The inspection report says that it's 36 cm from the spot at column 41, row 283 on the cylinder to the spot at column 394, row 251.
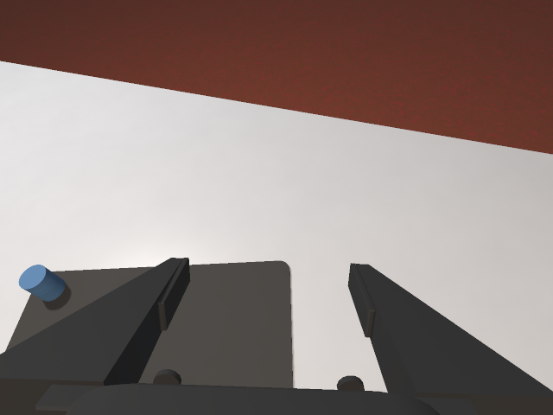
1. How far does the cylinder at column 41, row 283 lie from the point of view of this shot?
~33.9 cm.
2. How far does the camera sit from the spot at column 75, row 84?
~61.7 cm.
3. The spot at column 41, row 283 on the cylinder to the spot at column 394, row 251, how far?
36 cm.
